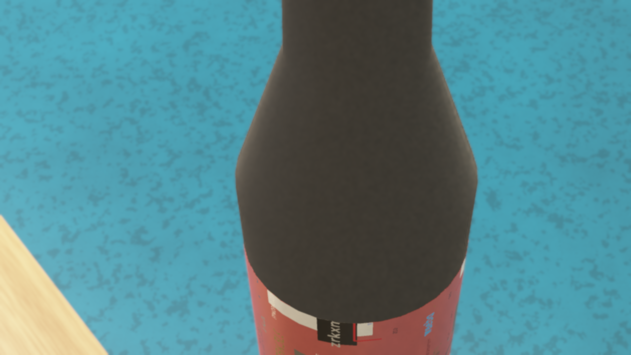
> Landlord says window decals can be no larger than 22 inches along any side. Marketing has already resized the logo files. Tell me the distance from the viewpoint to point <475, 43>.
18.2 inches.
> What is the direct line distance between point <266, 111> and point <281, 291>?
1.9 inches.
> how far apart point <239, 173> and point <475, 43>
11 inches.
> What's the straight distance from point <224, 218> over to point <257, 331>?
5.4 inches.
